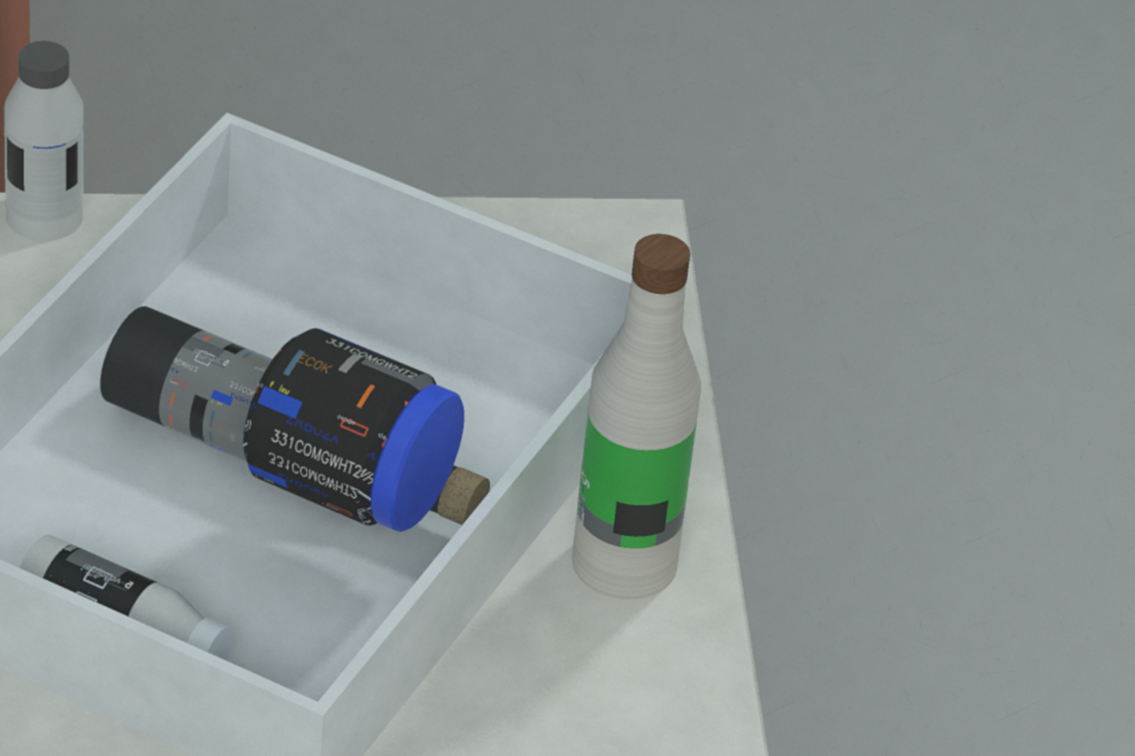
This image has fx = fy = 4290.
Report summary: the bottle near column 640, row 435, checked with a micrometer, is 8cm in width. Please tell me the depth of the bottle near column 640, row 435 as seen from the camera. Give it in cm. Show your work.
Physical size = 8.0 cm (as stated)
Opposite edges: (587, 410), (696, 422)
Size in the image = √((696 - 587)² + (422 - 410)²) = 110 px
Depth = focal length · physical size / size in the image = 4290 · 8.0 / 110 = 312.0 cm
